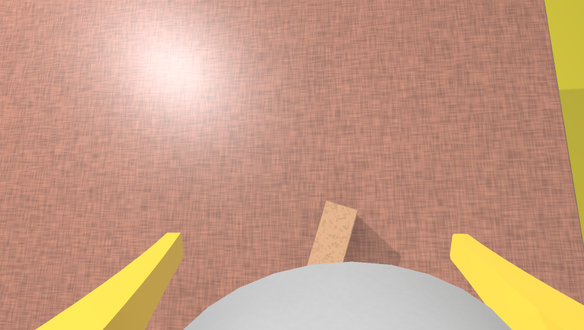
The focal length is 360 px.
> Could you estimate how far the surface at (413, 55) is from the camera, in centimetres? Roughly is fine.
~47 cm.
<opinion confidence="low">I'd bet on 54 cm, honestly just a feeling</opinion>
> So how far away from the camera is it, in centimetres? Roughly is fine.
~47 cm.
